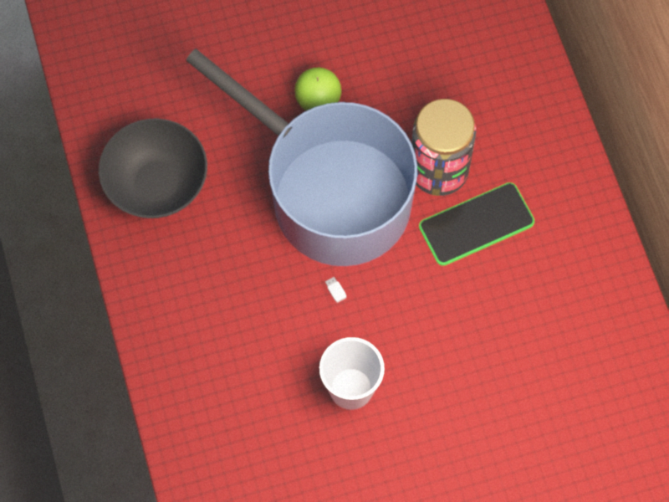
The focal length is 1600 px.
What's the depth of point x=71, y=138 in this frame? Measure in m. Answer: 2.3 meters.
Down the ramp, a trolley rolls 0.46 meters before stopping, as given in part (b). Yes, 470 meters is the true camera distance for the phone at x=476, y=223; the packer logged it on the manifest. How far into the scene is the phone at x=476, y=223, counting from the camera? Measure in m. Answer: That 470 meters doesn't fit this picture. I'd estimate 2.24 meters.
